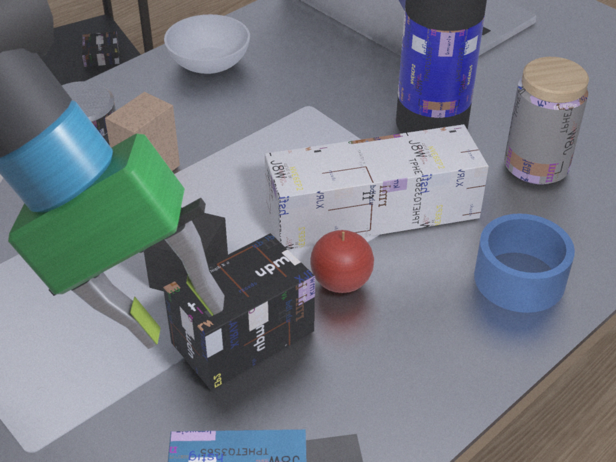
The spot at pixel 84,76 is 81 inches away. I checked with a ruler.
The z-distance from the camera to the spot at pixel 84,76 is 81 inches.
